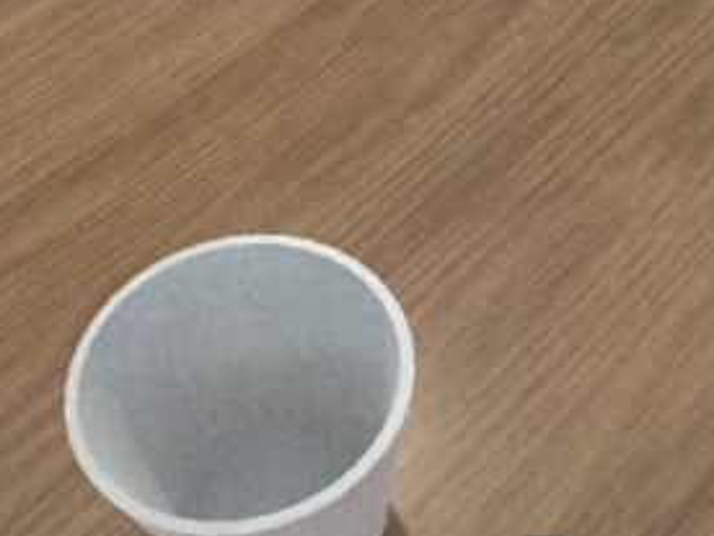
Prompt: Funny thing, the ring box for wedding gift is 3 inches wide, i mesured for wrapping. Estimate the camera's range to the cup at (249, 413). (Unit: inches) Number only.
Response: 10.8

